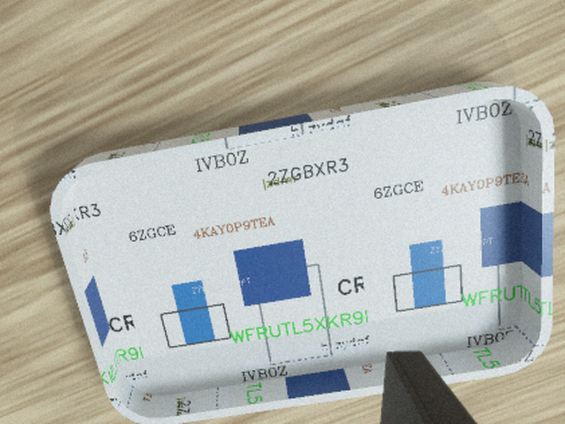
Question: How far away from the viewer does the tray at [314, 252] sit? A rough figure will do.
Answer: 0.26 meters

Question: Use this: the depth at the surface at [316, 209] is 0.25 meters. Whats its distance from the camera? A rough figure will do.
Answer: 0.25 meters

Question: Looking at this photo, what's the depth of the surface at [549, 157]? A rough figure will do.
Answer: 0.23 meters

